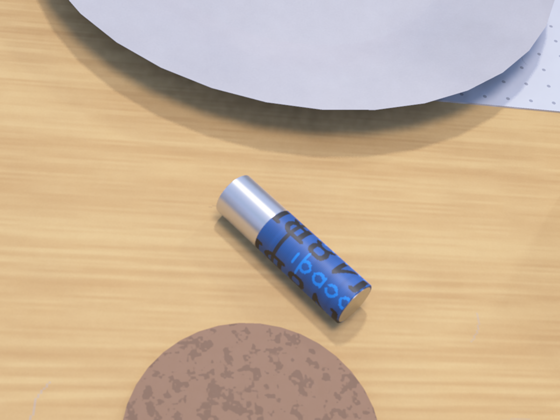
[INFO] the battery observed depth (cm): 30.9
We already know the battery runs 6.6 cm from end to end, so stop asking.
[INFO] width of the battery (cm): 1.8
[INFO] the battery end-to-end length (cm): 6.6
